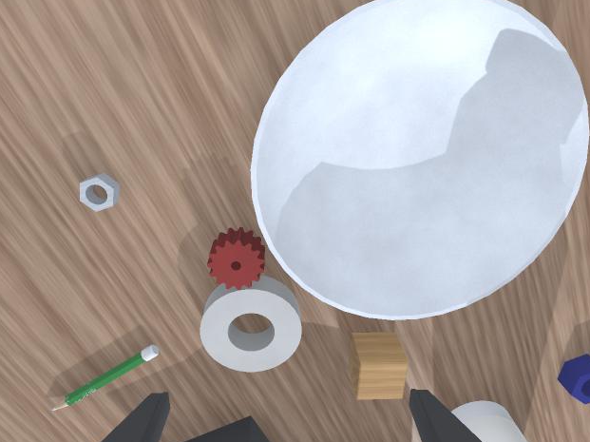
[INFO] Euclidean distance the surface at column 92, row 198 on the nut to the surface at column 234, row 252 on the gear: 9.2cm.
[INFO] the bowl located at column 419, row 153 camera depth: 24.5cm.
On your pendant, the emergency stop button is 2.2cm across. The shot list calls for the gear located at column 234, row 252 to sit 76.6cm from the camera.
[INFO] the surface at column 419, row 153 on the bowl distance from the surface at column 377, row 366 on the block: 14.4cm.
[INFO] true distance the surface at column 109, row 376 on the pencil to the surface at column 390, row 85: 27.9cm.
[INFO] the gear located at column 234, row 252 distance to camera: 24.6cm.
